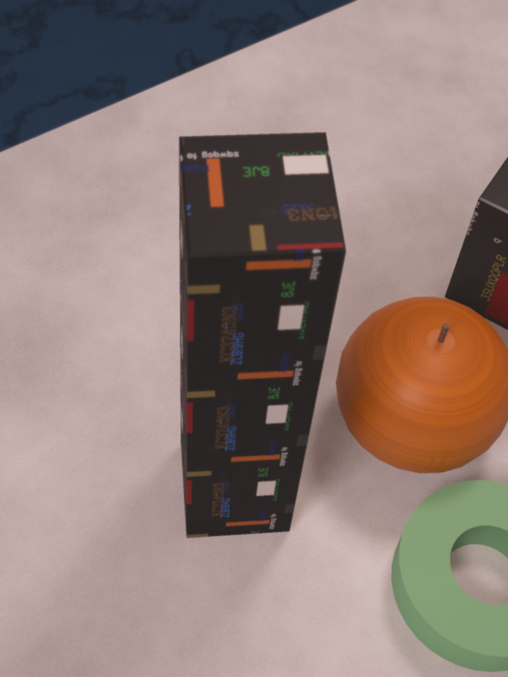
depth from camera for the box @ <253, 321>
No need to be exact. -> 31 centimeters.
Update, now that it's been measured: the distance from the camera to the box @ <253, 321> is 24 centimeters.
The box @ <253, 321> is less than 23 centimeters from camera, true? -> No.
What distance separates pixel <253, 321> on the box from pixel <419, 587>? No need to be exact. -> 12 centimeters.
